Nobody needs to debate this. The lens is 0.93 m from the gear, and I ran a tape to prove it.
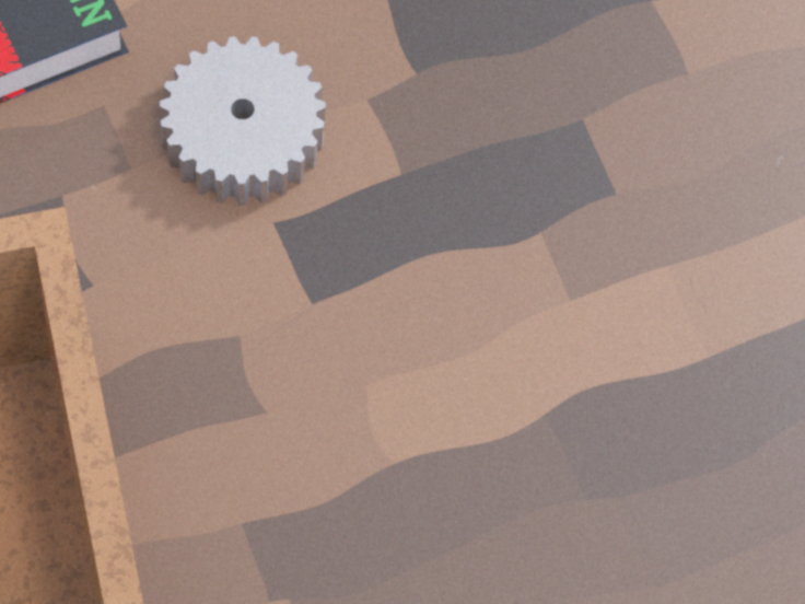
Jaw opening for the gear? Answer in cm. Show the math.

Depth ~ 93.0 cm (given)
Opposite edges: (161, 121), (324, 121)
Size in pixels = 324 - 161 = 163 px
Focal length ~ 3160 px
Real size = depth * size in pixels / focal length = 93.0 * 163 / 3160 = 4.8 cm
